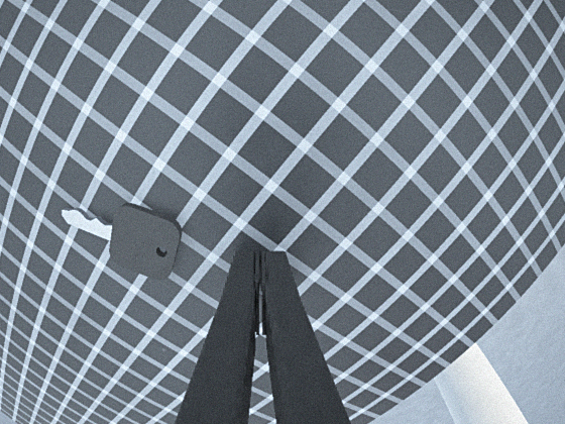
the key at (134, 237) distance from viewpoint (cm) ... 10
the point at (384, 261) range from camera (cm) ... 11
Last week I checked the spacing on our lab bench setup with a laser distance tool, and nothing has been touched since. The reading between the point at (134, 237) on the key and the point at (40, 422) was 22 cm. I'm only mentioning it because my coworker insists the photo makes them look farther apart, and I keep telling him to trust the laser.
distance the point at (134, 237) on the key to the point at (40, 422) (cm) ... 22
